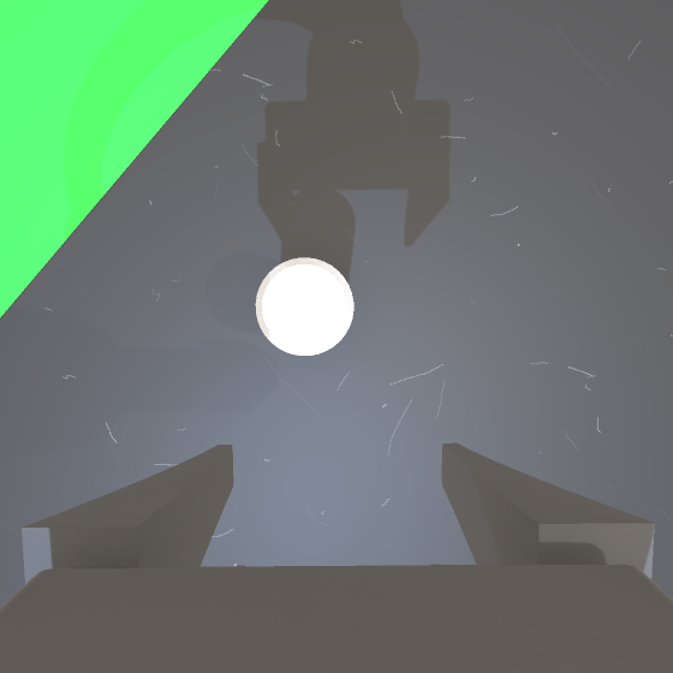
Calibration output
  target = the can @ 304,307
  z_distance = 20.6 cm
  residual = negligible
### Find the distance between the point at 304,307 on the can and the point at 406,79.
18.8 cm

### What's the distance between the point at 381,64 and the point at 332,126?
4.9 cm

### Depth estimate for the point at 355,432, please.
31.8 cm

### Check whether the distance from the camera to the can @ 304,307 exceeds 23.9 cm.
No

